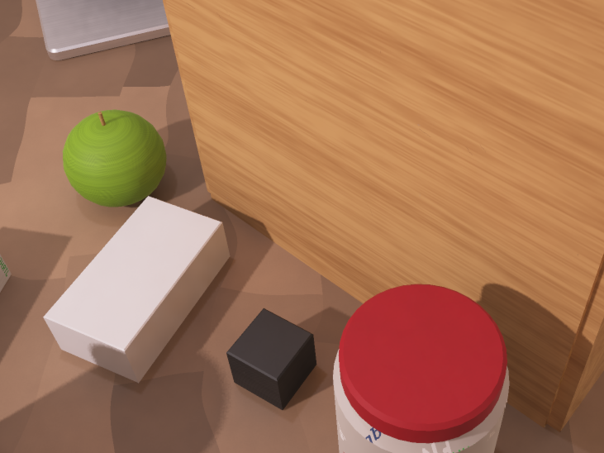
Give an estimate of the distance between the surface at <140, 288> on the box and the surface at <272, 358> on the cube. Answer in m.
0.094 m.
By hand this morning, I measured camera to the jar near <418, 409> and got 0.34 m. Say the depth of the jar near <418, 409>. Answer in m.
0.34 m.
